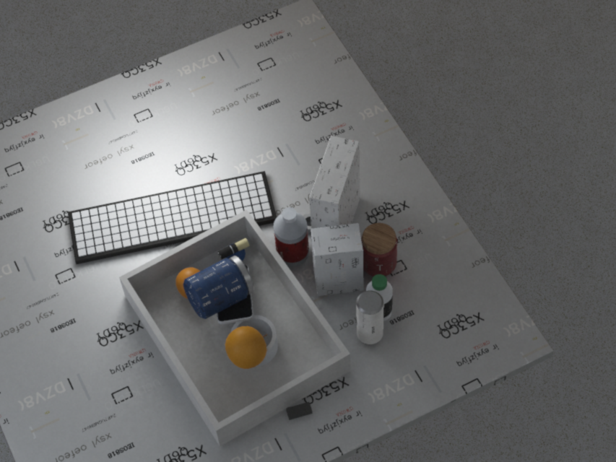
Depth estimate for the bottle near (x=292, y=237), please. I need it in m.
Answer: 2.72
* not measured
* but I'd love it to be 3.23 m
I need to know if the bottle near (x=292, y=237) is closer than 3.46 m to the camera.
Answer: Yep.
